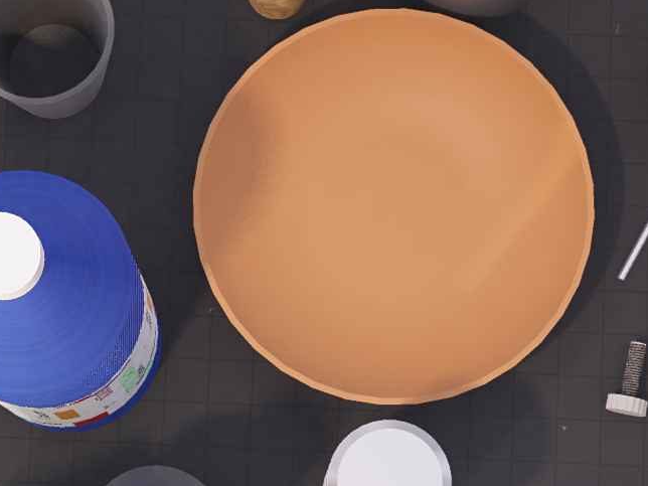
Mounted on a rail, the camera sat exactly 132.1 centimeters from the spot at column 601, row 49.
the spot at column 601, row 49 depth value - 132.1 centimeters.
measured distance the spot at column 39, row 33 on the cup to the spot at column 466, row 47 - 22.6 centimeters.
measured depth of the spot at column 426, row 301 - 129.6 centimeters.
